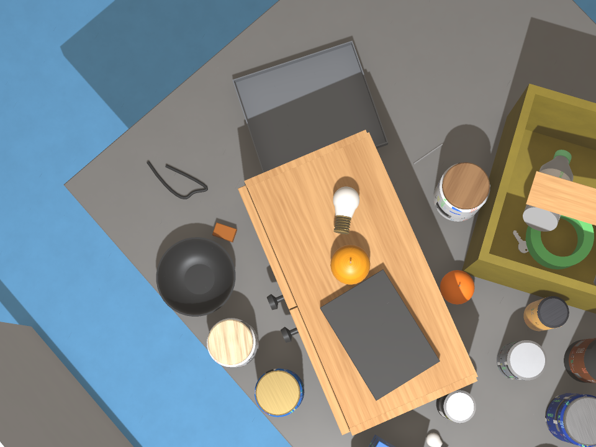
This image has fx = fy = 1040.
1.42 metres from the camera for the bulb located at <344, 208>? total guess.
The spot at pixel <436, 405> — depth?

1.81 metres

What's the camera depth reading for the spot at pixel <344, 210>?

1.64 metres

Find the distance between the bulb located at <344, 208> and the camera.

1.64 metres

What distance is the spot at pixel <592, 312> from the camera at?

1.83 metres

